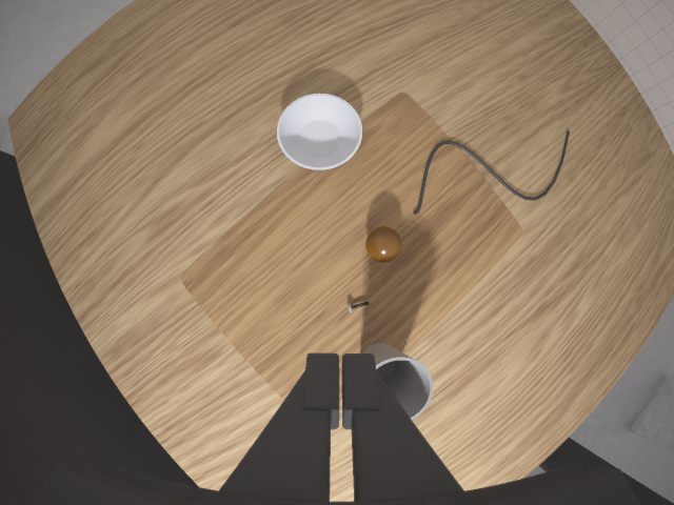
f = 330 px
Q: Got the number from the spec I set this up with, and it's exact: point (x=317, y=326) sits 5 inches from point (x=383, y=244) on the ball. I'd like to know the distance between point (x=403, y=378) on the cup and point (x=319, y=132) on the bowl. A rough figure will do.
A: 12 inches
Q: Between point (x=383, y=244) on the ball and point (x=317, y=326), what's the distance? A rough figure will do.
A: 5 inches
